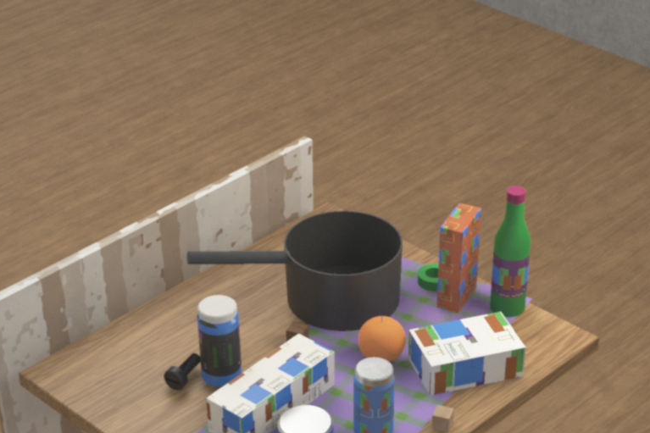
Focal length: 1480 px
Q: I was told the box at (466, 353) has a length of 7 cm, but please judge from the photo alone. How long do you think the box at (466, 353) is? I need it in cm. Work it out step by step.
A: Depth: about 235.1 cm
Opposite edges: (412, 364), (521, 342)
Span in the image = sqrt((521 - 412)^2 + (364 - 342)^2) = 111 px
Real span = depth * span in the image / focal length = 235.1 * 111 / 1480 = 17.6 cm
